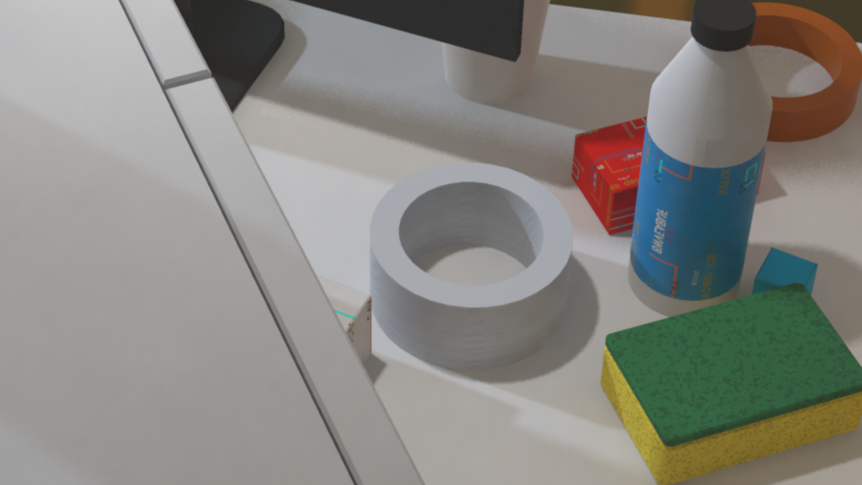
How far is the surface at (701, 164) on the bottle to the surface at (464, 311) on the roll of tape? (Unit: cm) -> 13.9 cm
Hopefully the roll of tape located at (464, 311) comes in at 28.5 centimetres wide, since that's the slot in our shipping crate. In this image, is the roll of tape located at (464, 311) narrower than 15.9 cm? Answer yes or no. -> Yes
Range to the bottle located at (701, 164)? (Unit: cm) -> 96.2 cm
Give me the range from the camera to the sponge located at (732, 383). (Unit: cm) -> 95.6 cm
